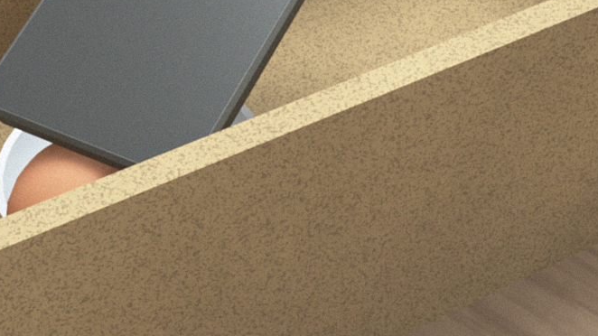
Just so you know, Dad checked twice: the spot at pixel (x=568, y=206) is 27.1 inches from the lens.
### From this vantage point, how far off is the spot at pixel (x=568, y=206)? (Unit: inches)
27.1 inches

